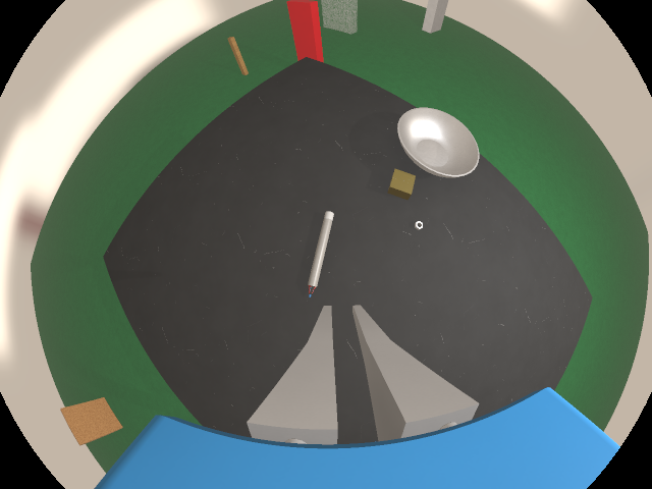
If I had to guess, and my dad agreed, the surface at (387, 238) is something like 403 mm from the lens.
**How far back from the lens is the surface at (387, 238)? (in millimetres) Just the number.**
359

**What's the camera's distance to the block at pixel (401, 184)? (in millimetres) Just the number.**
354

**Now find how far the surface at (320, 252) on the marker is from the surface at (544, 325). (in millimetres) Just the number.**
509

